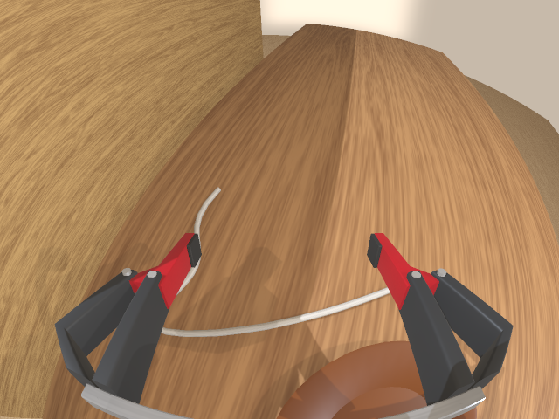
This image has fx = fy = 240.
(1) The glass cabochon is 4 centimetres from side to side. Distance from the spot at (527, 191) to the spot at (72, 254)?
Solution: 82 centimetres
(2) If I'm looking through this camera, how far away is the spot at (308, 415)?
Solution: 12 centimetres
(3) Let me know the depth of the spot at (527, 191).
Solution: 24.6 centimetres
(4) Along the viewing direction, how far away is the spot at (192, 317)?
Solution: 17.5 centimetres
